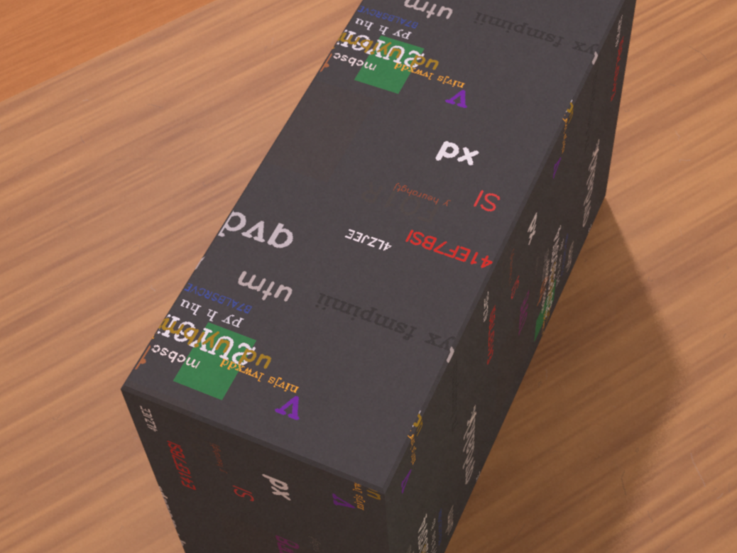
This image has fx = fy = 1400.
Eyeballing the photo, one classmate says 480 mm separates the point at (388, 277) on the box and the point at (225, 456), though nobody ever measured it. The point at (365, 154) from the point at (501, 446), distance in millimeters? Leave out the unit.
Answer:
107
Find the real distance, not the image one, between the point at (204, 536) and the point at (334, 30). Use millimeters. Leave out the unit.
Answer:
201
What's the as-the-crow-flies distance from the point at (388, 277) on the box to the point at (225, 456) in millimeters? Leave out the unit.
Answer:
52
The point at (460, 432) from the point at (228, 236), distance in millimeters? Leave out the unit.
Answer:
73
